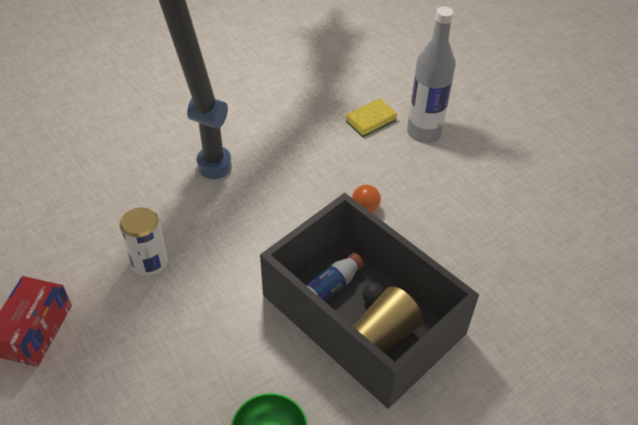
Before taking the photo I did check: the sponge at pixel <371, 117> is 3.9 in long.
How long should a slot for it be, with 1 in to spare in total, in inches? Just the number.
4.9
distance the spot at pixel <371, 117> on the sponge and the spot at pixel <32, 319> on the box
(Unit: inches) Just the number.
31
